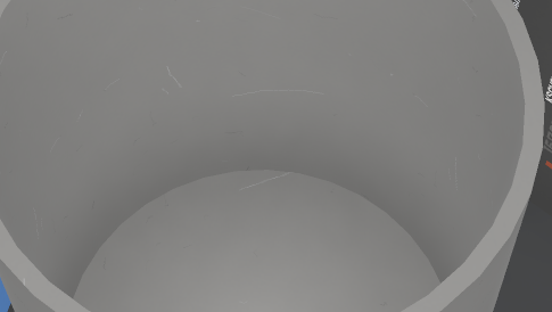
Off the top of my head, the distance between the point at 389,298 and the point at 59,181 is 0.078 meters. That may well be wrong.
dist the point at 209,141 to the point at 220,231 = 0.021 meters
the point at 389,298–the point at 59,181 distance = 0.08 meters
